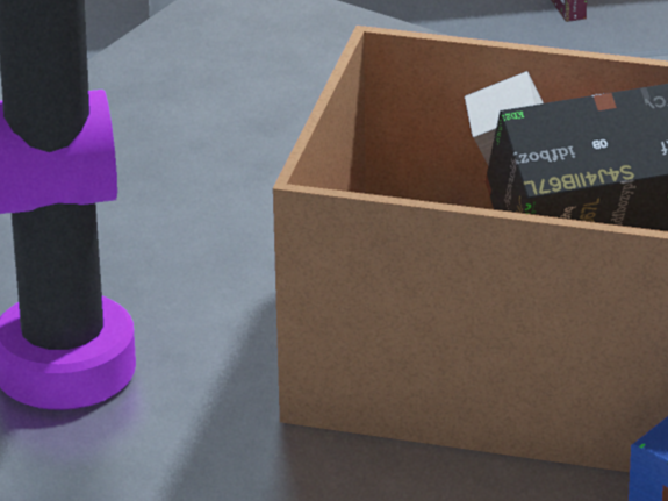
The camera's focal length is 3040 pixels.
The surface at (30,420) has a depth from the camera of 1.88 m.
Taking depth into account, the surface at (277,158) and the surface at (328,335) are 0.33 m apart.
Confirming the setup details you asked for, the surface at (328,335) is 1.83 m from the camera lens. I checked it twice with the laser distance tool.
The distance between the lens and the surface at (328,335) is 1.83 m.
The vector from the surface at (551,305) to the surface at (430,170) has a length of 0.23 m.
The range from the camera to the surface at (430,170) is 1.98 m.
